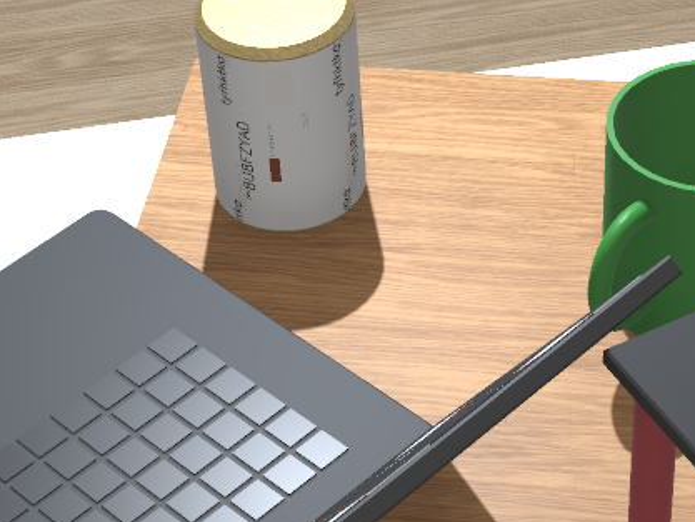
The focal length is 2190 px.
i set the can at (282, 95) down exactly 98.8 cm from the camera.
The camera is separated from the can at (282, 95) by 98.8 cm.
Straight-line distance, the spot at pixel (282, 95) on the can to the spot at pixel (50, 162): 16.5 cm.
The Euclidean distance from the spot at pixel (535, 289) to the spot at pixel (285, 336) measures 12 cm.
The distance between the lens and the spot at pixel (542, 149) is 108.4 cm.
